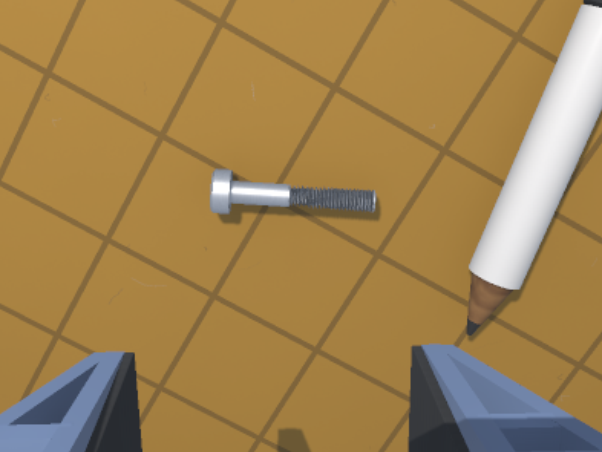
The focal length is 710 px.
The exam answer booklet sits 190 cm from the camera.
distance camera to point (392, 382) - 21 cm
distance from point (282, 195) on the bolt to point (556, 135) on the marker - 7 cm
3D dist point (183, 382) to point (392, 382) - 6 cm
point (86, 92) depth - 18 cm
